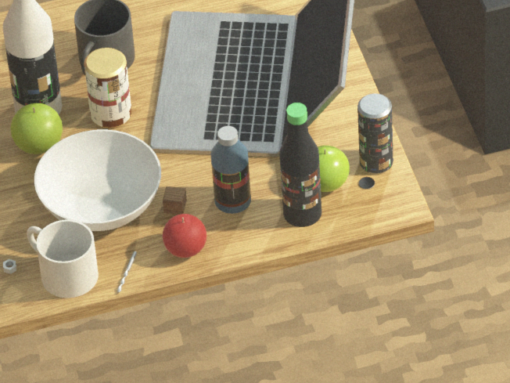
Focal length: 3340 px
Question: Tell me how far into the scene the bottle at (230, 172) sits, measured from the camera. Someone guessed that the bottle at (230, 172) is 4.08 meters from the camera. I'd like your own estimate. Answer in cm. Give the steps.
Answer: True size ≈ 5.6 cm
Edge pixels: (212, 171), (248, 168)
Size in the image = sqrt((248 - 212)^2 + (171 - 168)^2) = 36 px
Distance from the camera = focal length * true size / size in the image = 3340 * 5.6 / 36 = 519.6 cm
